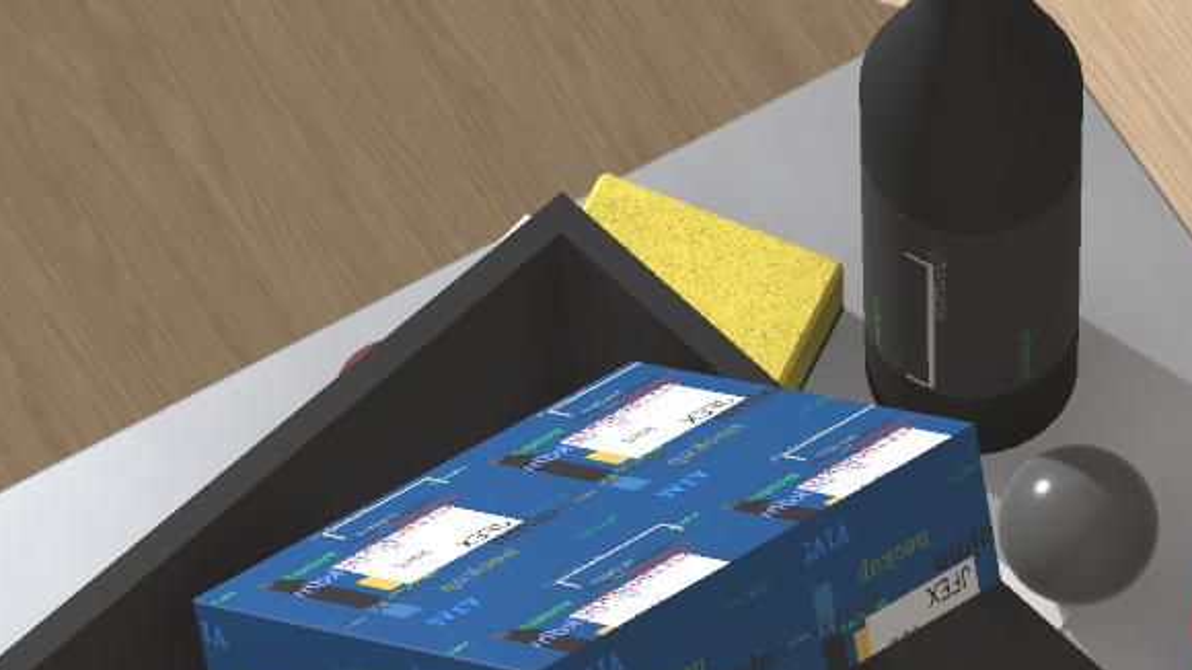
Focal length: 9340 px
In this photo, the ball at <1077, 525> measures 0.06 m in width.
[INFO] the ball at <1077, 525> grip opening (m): 0.06
